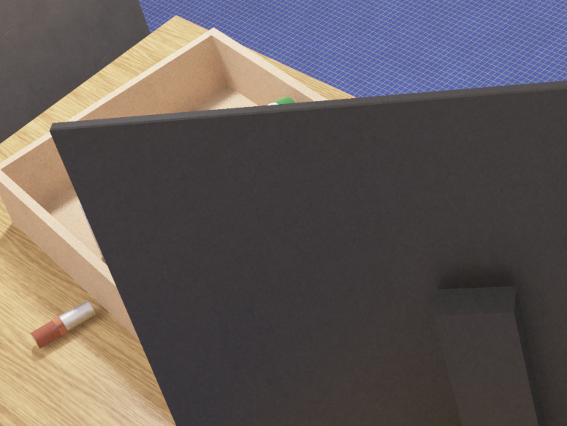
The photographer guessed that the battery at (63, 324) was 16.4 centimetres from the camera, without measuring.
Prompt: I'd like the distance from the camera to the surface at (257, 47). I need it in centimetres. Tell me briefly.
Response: Roughly 335.8 centimetres from the viewpoint.

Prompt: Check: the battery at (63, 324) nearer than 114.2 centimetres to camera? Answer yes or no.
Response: no

